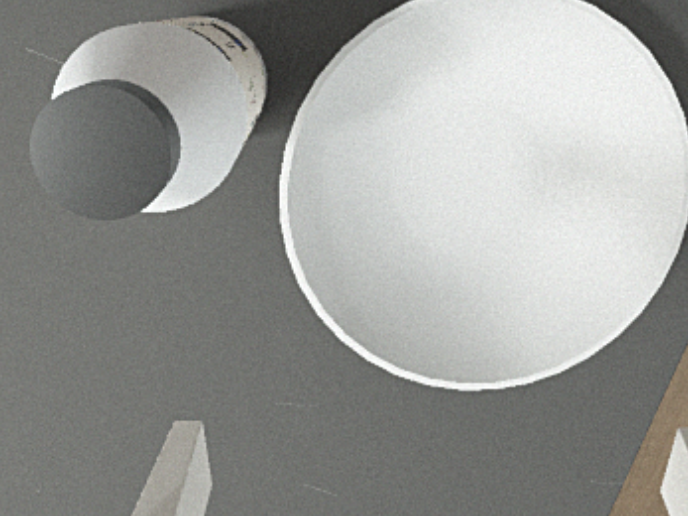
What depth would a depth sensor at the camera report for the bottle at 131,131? 169 millimeters.
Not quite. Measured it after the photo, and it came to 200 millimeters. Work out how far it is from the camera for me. 200 millimeters.
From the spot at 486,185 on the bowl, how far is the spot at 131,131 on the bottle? 237 millimeters.
